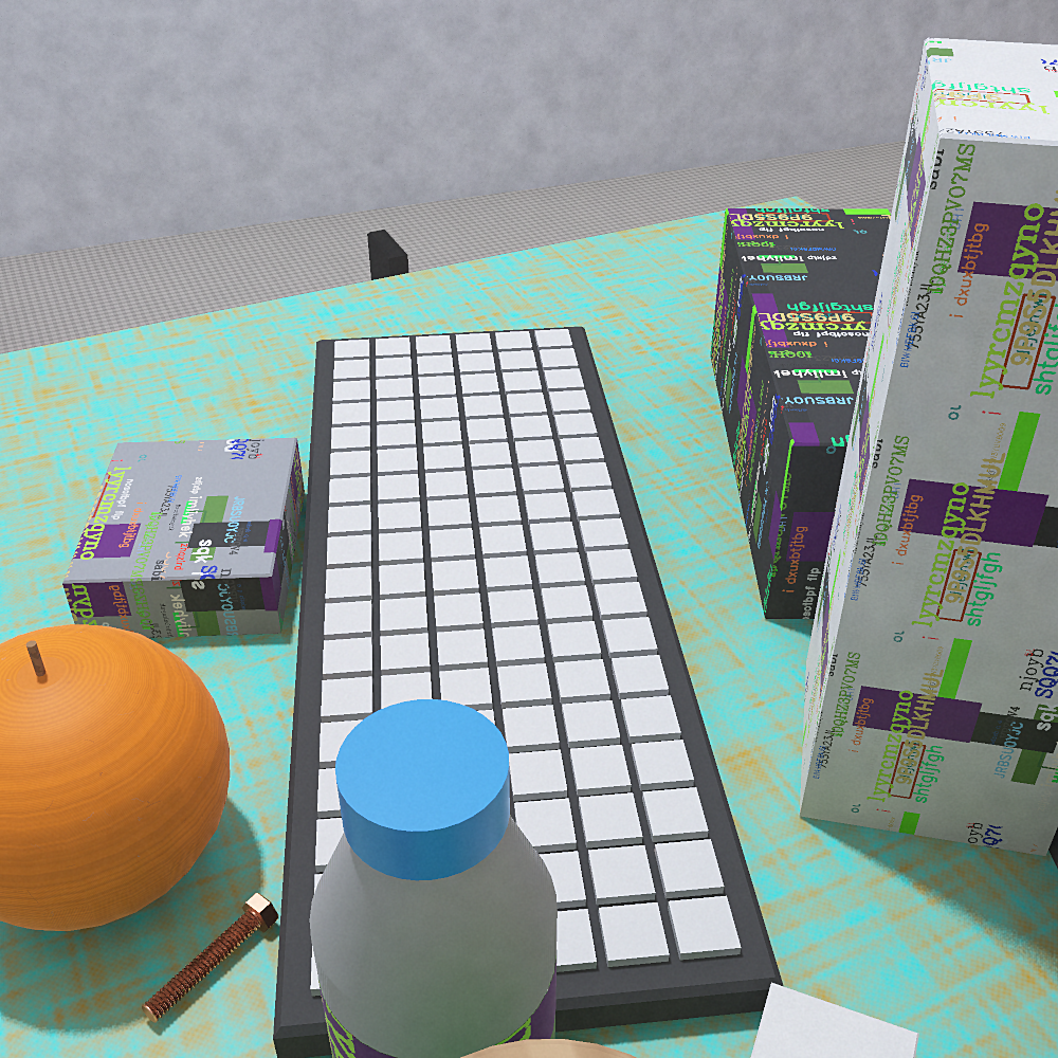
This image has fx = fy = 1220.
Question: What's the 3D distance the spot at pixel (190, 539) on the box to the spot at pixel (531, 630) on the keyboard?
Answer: Roughly 128 millimetres

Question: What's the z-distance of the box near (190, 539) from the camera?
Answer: Roughly 436 millimetres

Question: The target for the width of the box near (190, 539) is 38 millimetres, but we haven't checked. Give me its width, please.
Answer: Roughly 78 millimetres

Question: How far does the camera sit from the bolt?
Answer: Roughly 326 millimetres

